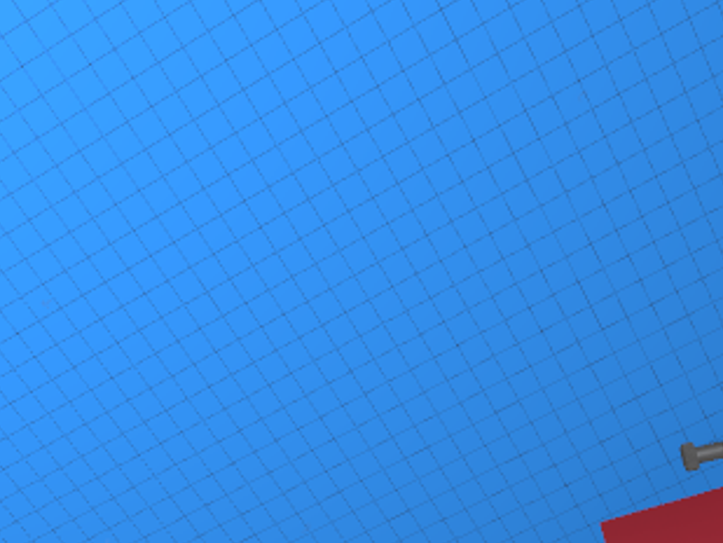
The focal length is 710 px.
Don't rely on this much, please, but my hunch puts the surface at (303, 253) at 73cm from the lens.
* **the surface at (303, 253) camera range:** 24.1cm
